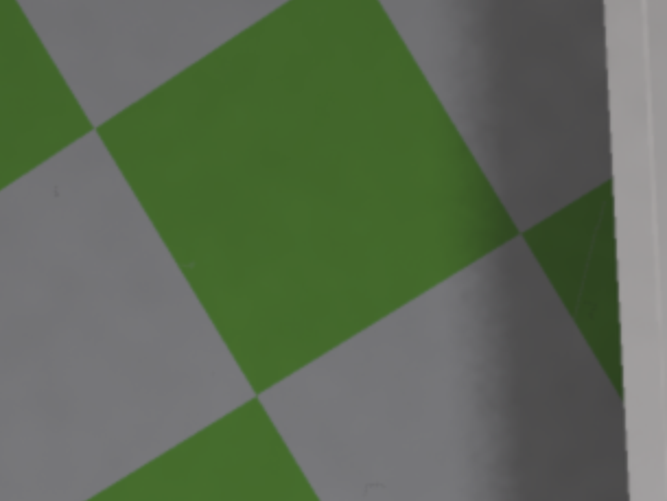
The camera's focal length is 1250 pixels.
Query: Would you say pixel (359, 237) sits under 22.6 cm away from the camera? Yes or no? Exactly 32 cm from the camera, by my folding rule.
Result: No.
